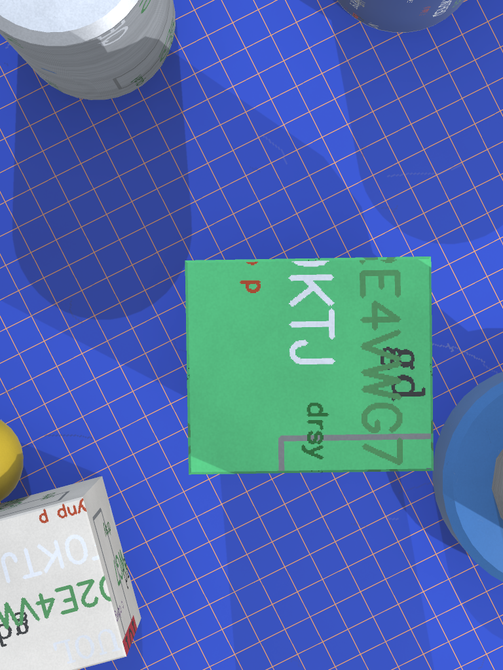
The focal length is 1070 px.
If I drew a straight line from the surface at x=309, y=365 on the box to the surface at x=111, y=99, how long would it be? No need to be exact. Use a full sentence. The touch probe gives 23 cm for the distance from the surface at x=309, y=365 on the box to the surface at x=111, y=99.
Measured point to point, the surface at x=309, y=365 on the box and the surface at x=111, y=99 are 23 cm apart.
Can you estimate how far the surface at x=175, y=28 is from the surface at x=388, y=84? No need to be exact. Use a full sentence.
In the real scene, the surface at x=388, y=84 and the surface at x=175, y=28 are separated by 10 cm, point to point.
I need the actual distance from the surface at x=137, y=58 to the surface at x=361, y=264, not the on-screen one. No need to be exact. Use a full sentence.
The surface at x=137, y=58 and the surface at x=361, y=264 are 18 cm apart.
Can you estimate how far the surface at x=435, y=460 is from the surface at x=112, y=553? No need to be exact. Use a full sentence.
Measured in 3D, the distance from the surface at x=112, y=553 to the surface at x=435, y=460 is 15 cm.
